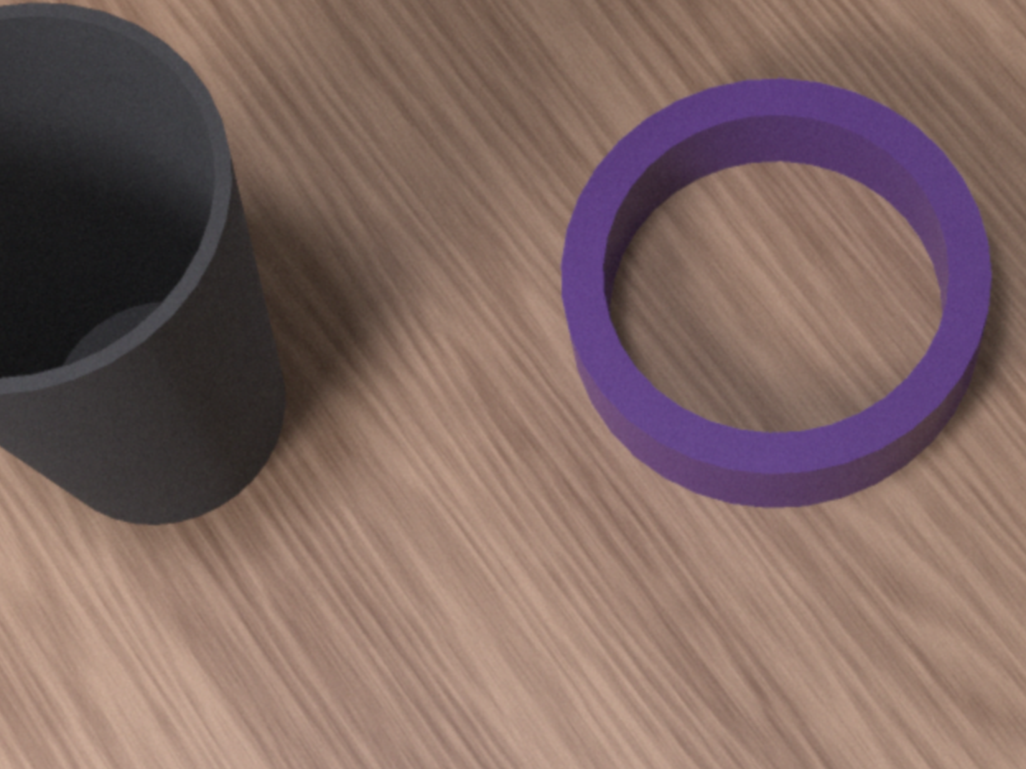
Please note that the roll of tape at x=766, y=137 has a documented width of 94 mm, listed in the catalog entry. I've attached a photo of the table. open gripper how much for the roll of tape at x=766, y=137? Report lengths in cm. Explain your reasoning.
Actual size ≈ 9.4 cm (given)
There's nothing to calculate: the width is 9.4 cm.
